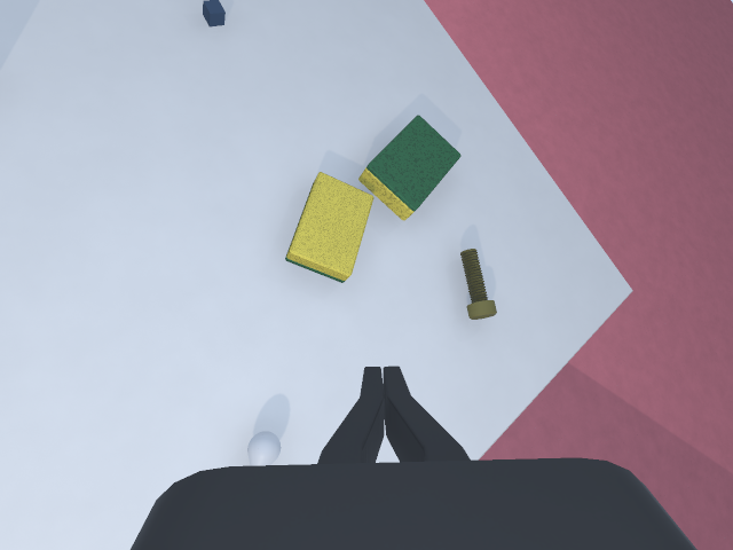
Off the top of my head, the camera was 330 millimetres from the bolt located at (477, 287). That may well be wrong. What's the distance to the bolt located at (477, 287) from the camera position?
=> Somewhere near 481 millimetres.
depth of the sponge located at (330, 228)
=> 433 millimetres or so.
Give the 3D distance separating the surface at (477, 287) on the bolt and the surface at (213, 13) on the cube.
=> Somewhere around 419 millimetres.
